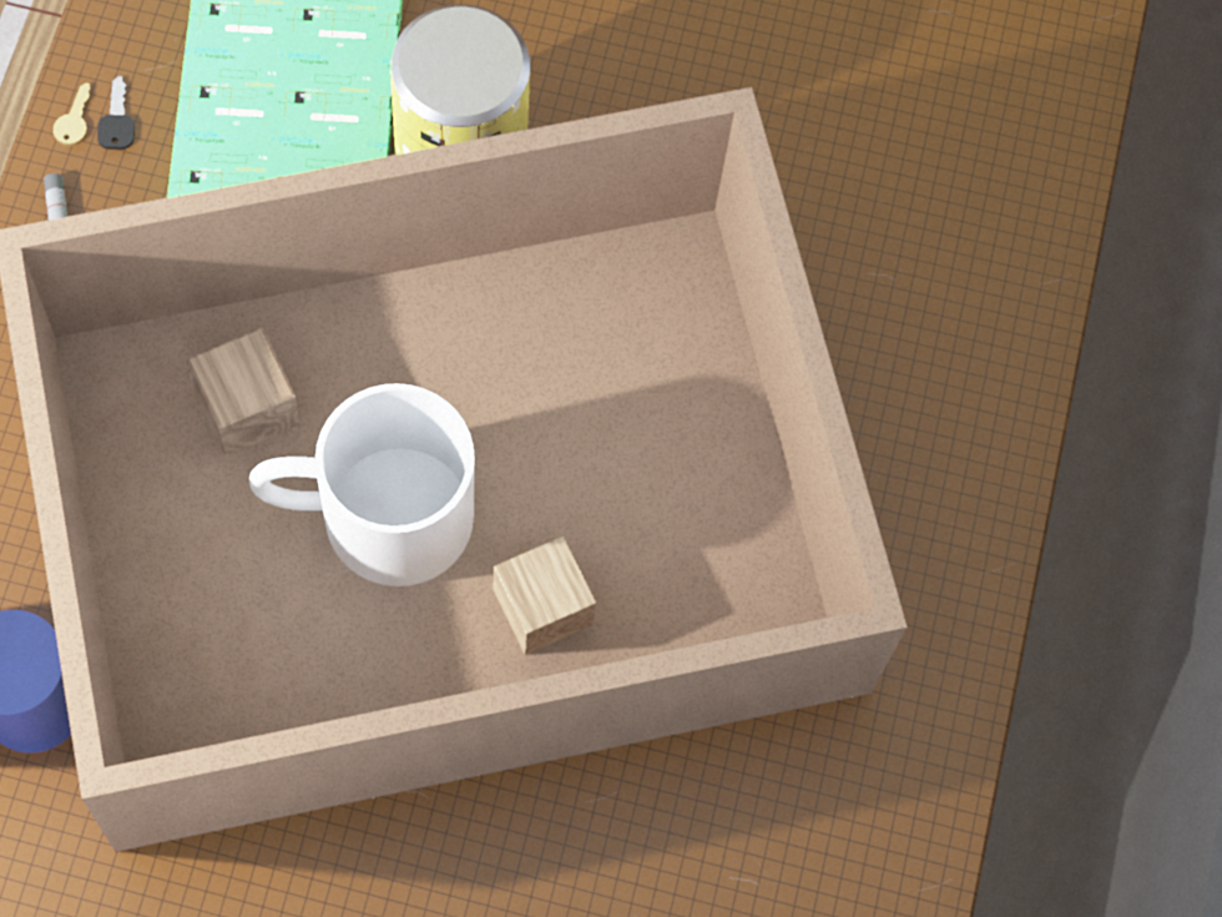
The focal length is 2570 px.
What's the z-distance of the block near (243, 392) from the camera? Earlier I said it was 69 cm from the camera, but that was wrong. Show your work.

Physical size ≈ 4.5 cm
Opposite edges: (204, 408), (283, 374)
Apparent size = sqrt((283 - 204)^2 + (408 - 374)^2) = 86 px
Distance = focal length * physical size / apparent size = 2570 * 4.5 / 86 = 134.5 cm
